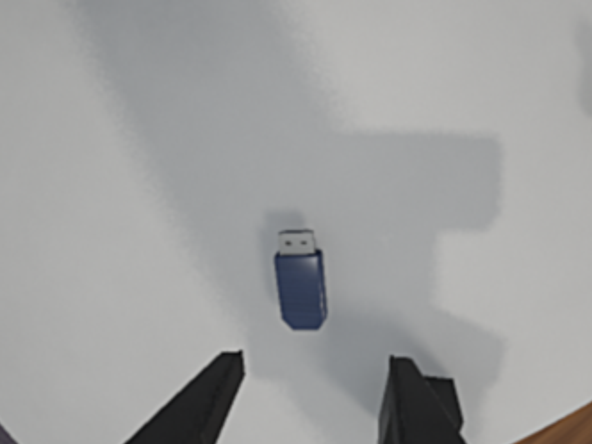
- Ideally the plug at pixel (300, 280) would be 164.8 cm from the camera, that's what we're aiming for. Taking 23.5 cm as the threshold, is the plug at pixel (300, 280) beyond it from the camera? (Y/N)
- N
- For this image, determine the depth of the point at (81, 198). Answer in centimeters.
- ~18.8 cm
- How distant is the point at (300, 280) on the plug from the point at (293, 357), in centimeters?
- ~4.4 cm
